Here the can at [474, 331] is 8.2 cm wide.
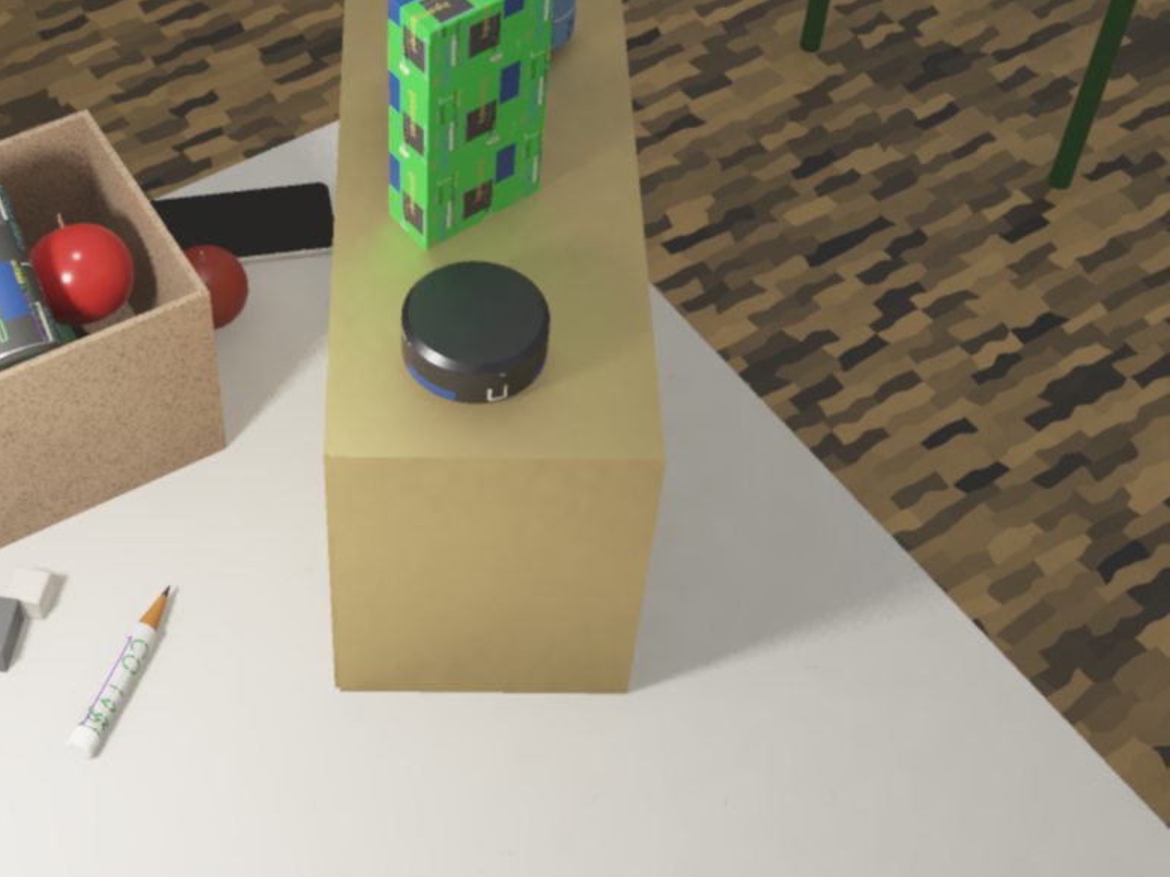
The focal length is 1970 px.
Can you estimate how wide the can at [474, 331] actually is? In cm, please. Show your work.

Real span = 8.2 cm (as stated)
So the width is 8.2 cm.
